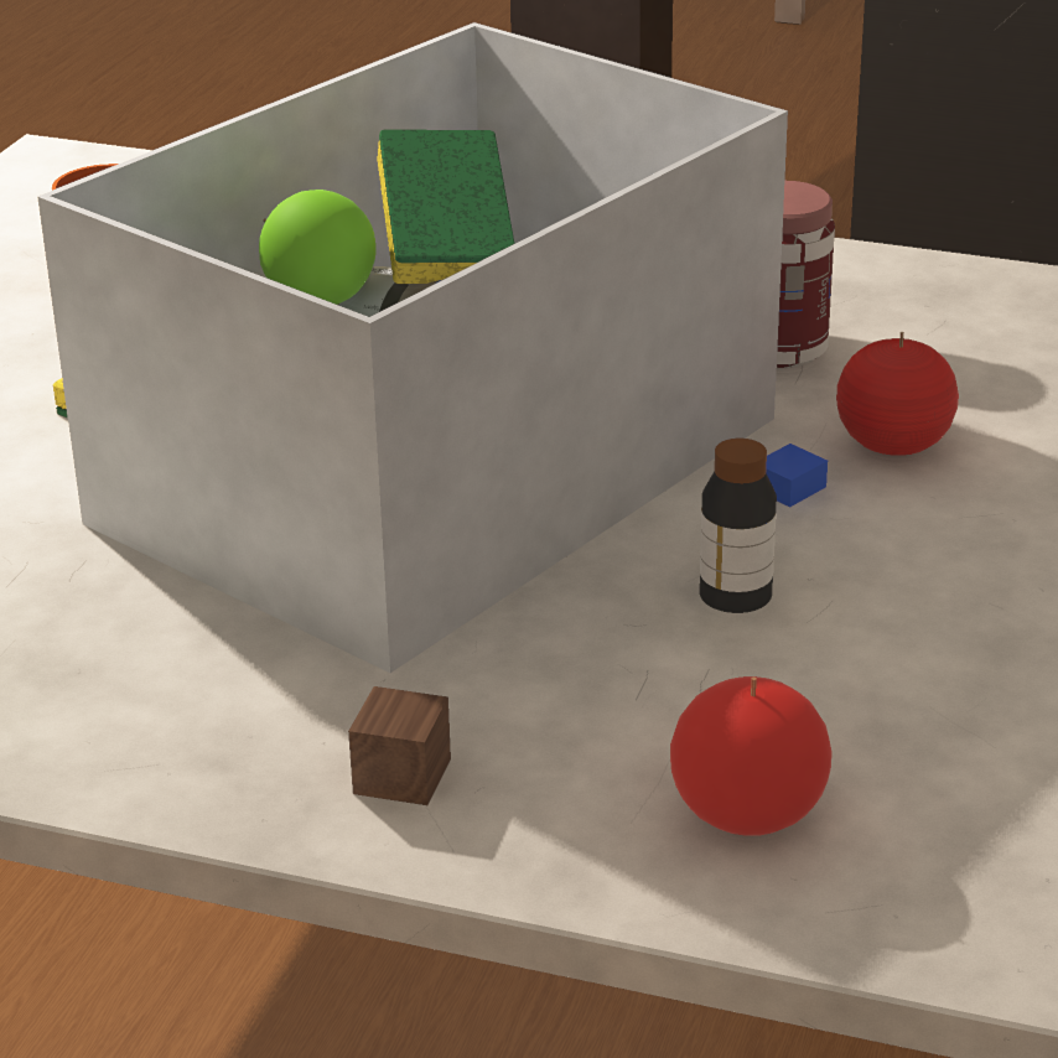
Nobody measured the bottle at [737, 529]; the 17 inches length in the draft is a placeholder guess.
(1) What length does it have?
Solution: Approximately 4.1 inches.
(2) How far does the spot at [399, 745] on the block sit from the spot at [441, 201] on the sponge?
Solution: Somewhere around 15.3 inches.
